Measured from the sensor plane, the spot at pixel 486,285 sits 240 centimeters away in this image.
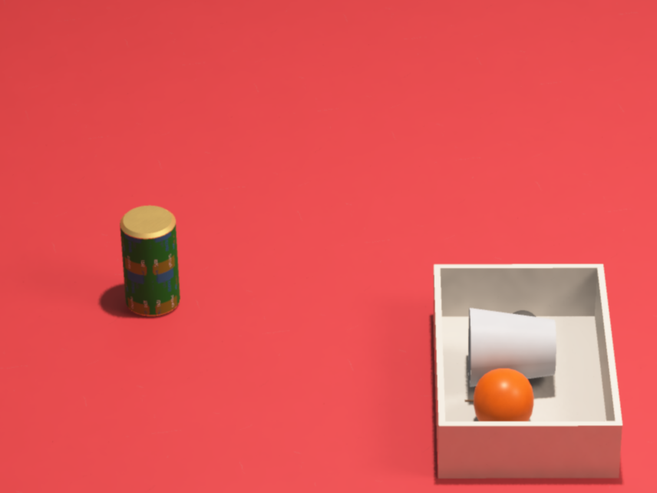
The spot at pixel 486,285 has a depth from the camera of 240 centimeters.
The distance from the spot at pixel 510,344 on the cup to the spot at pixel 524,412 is 7 centimeters.
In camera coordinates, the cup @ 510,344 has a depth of 229 centimeters.
